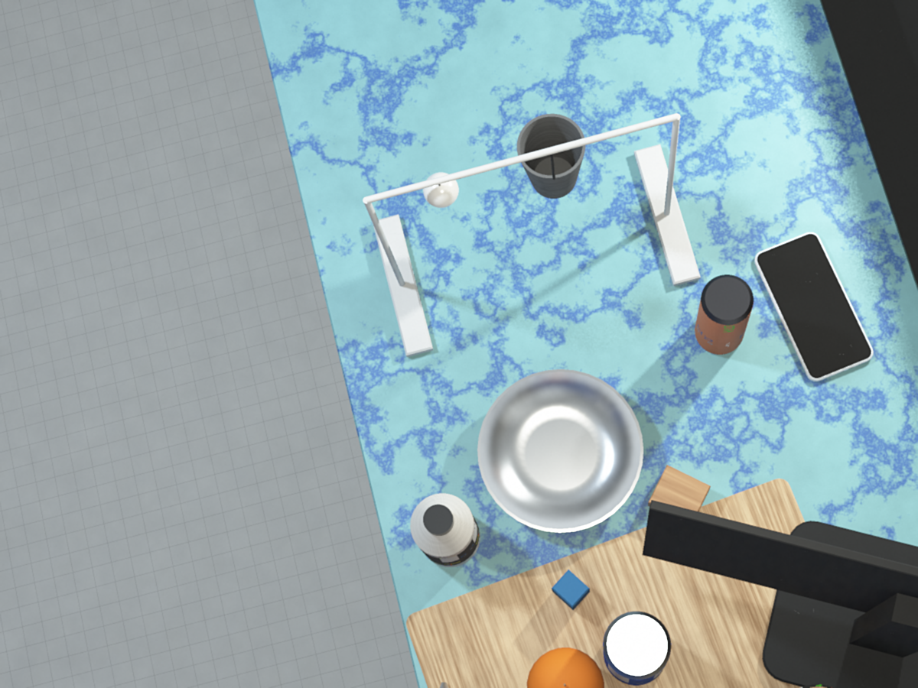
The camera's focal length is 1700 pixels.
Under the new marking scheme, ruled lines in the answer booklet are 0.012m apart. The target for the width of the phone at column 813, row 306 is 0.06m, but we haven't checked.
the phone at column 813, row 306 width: 0.07m
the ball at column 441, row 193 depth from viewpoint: 1.61m
